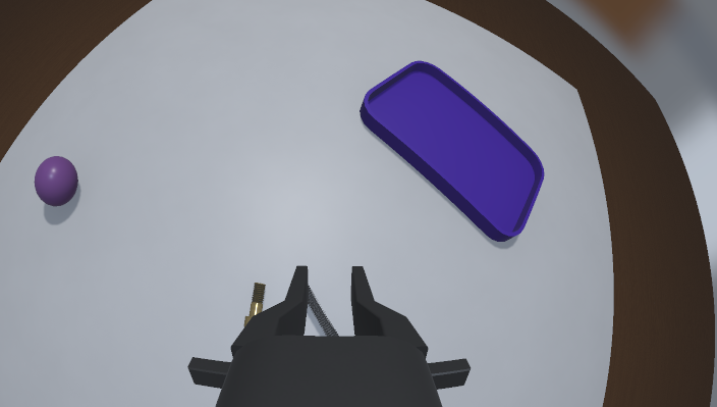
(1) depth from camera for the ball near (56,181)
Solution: About 13.8cm.
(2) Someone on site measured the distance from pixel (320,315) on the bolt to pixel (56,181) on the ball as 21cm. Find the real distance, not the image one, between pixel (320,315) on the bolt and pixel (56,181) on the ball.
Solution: 21cm.
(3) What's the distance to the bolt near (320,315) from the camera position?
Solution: About 17.6cm.
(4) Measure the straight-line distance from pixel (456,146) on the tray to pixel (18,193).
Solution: About 41.6cm.
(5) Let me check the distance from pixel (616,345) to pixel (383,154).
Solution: About 157.7cm.
